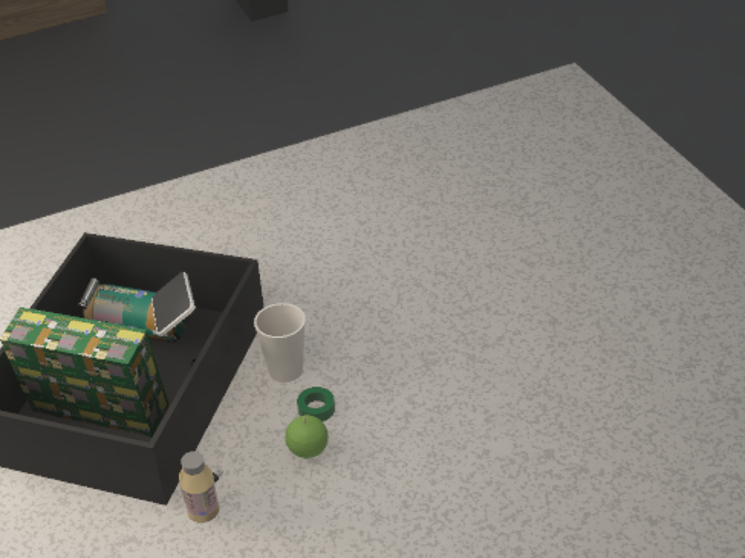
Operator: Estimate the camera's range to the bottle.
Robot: 1.56 meters.
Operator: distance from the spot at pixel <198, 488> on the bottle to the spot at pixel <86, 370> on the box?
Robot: 0.24 meters.
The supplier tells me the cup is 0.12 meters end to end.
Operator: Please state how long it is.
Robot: 0.12 meters.
